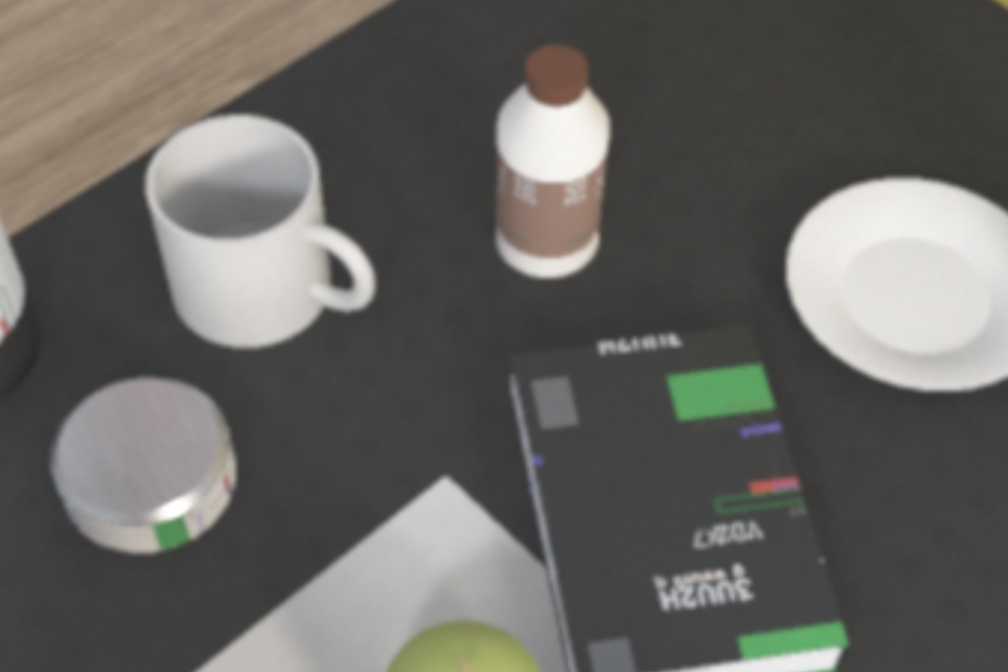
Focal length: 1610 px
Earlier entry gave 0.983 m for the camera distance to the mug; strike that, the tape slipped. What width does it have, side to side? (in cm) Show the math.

Depth ≈ 80.4 cm
Opposite edges: (164, 263), (318, 198)
Size in the image = √((318 - 164)² + (263 - 198)²) = 167 px
Real size = depth × size in the image / focal length = 80.4 × 167 / 1610 = 8.3 cm
